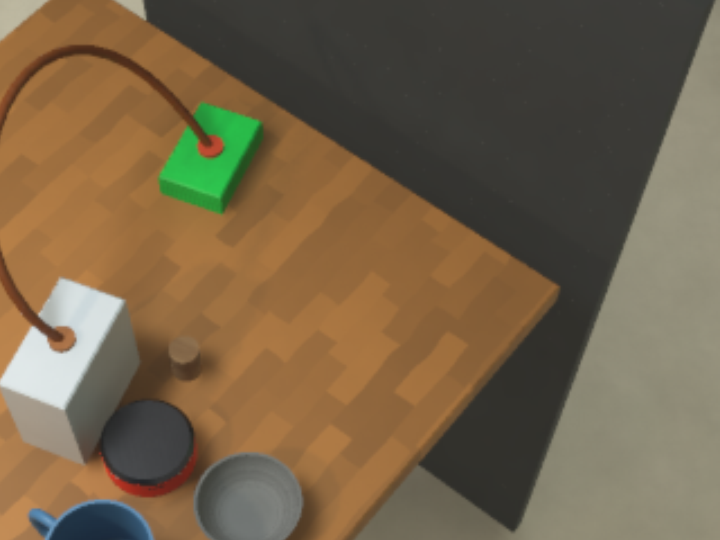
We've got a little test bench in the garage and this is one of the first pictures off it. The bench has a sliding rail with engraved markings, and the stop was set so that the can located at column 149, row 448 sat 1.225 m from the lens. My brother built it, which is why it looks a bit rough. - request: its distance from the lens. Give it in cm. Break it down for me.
Distance ~ 122.5 cm (your figure)
So the depth is 122.5 cm.
